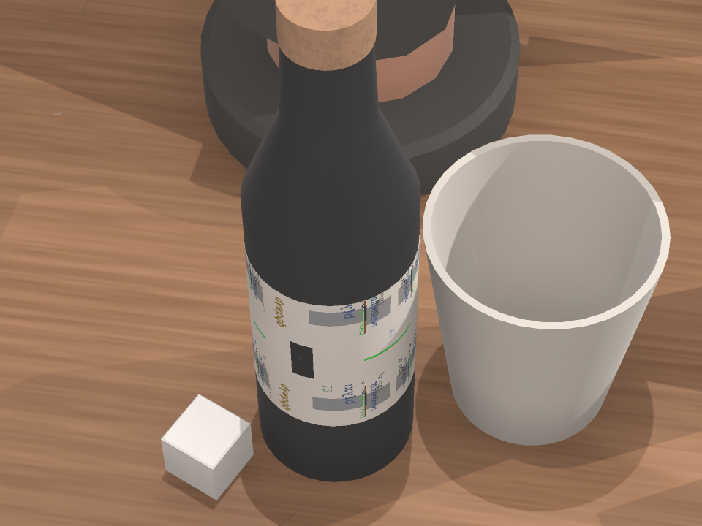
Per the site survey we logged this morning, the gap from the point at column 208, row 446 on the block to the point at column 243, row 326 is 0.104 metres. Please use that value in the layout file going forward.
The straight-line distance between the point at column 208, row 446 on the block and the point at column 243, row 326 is 0.104 metres.
